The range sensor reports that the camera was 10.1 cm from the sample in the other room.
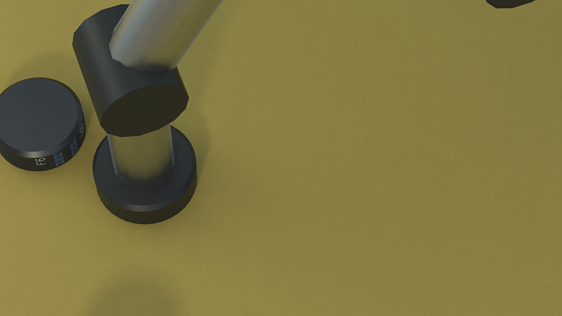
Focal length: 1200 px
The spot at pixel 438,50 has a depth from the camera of 118.4 cm.
